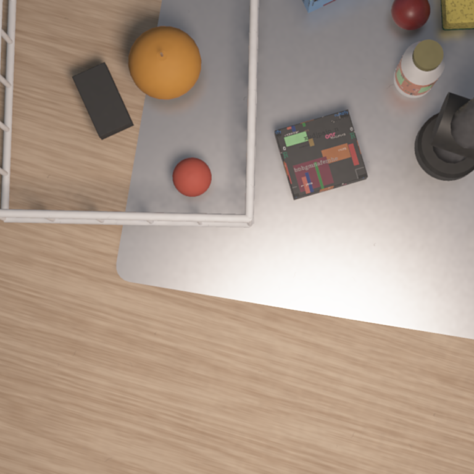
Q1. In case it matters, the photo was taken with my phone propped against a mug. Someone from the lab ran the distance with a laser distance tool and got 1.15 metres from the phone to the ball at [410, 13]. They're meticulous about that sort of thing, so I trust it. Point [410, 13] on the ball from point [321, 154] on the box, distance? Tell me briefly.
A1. I get 0.16 metres.

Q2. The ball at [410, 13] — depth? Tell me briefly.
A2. According to the information above, 1.15 metres.

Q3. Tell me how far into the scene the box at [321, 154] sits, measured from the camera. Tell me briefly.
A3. It's 1.15 metres away.

